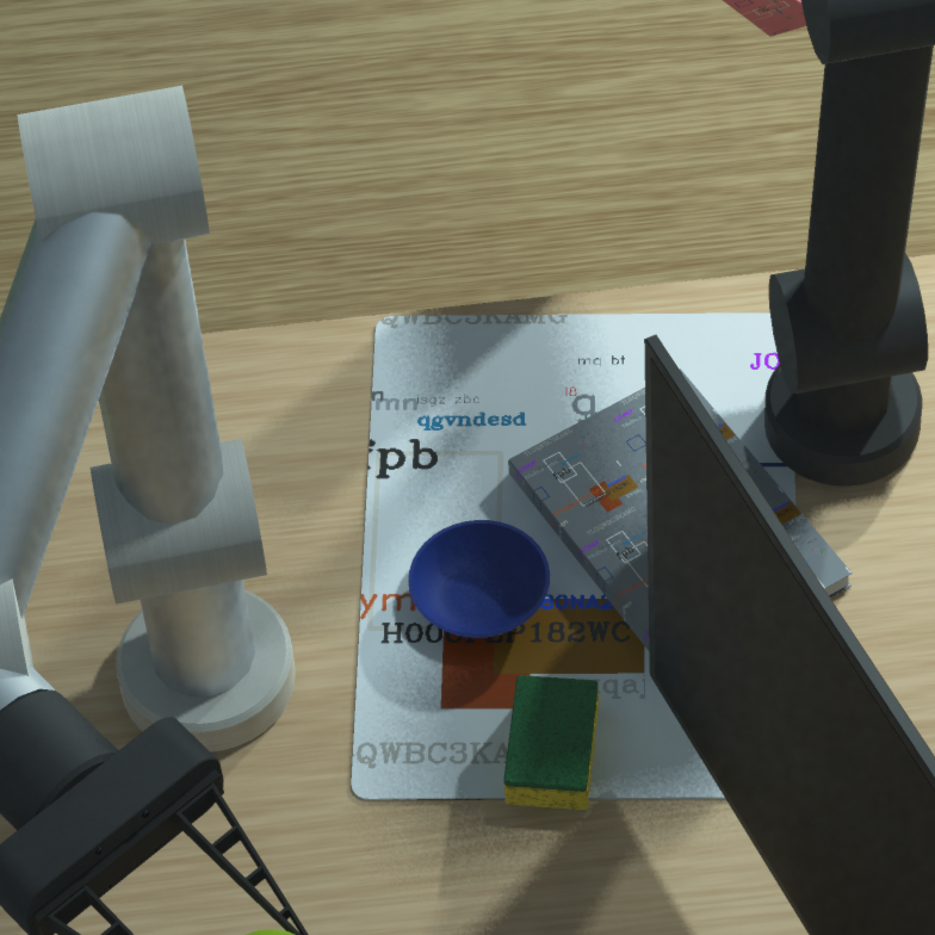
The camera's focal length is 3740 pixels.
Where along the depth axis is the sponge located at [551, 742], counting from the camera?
approx. 8.4 ft
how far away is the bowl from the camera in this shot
approx. 8.8 ft
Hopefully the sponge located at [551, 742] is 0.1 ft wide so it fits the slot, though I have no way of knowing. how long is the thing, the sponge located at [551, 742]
approx. 0.3 ft
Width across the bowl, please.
approx. 0.3 ft
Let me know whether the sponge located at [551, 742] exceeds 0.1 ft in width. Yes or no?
yes
